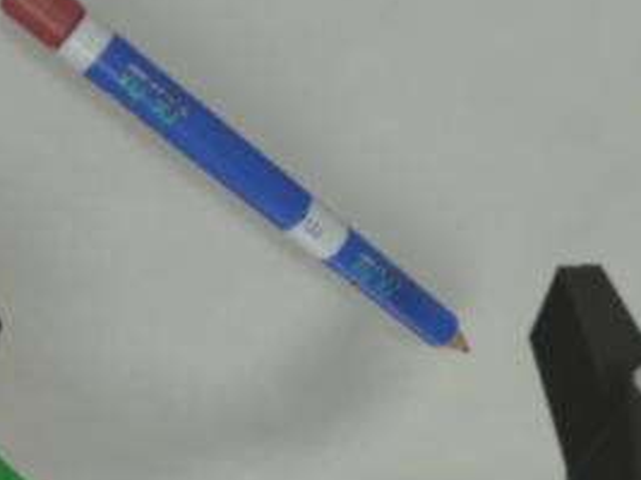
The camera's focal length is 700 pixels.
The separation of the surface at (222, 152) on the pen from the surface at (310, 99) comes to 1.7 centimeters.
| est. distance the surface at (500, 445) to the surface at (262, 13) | 14.1 centimeters. |
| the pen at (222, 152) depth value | 11 centimeters. |
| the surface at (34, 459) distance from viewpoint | 18.9 centimeters. |
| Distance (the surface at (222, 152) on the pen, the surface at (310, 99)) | 1.7 centimeters. |
